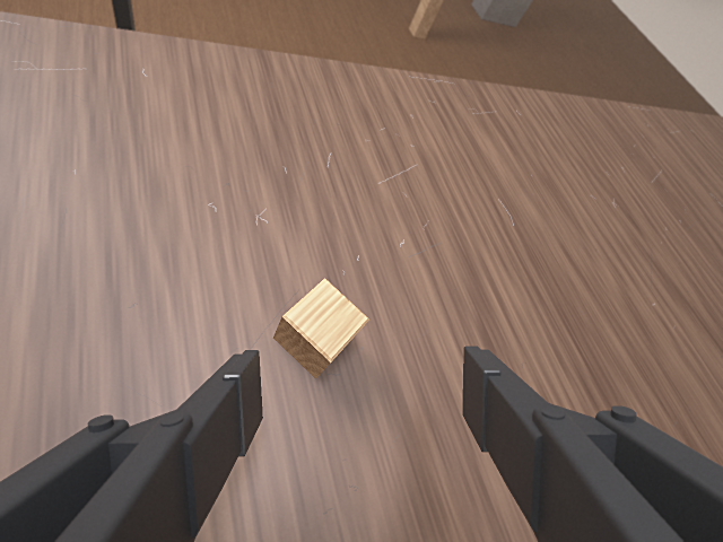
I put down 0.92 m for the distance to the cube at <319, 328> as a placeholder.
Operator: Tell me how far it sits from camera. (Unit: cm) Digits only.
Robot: 16.4
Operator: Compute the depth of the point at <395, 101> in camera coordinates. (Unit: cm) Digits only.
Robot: 31.7
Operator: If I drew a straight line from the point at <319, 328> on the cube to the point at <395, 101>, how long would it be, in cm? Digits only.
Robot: 22.9
